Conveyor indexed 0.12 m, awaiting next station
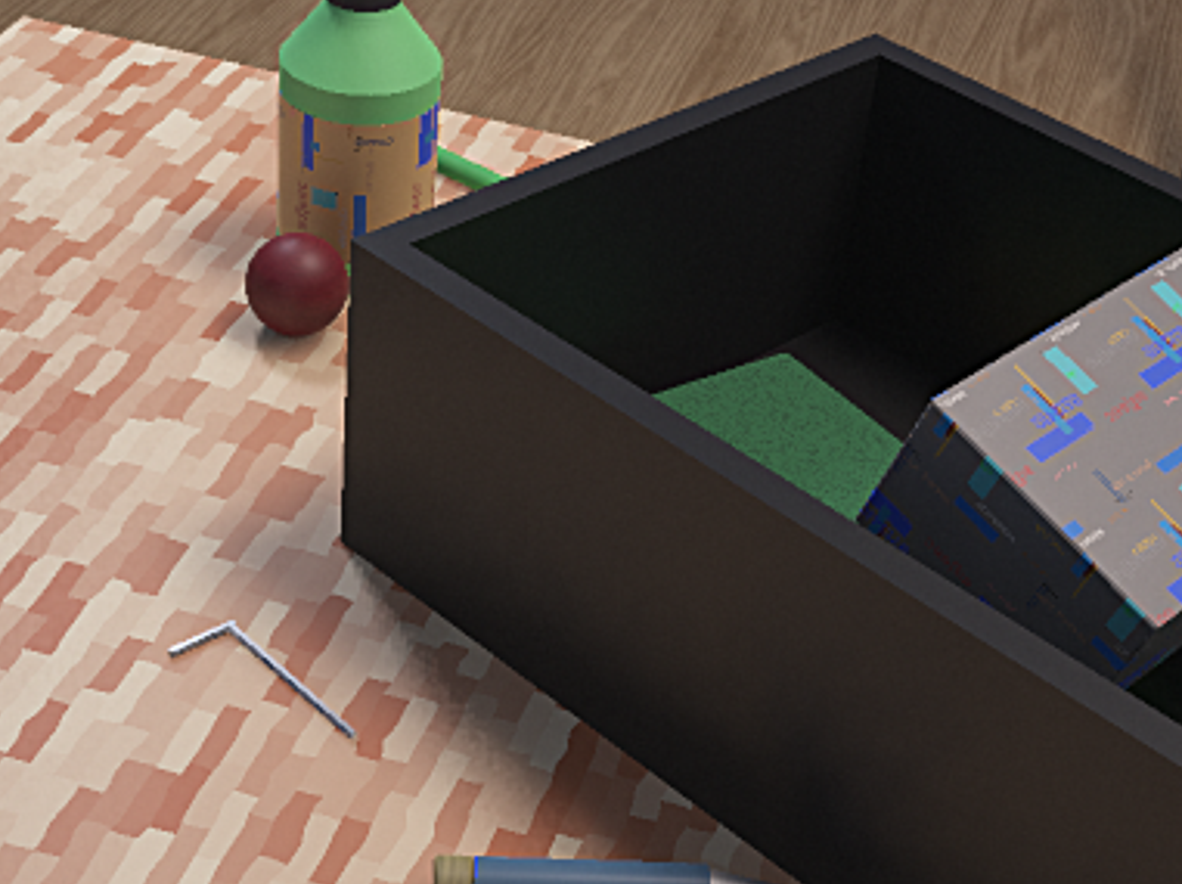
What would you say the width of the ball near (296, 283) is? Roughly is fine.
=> Around 0.04 m
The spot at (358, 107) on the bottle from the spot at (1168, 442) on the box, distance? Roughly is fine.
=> Around 0.36 m
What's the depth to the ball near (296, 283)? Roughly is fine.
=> Around 0.91 m
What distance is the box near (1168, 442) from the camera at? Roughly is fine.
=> Around 0.69 m
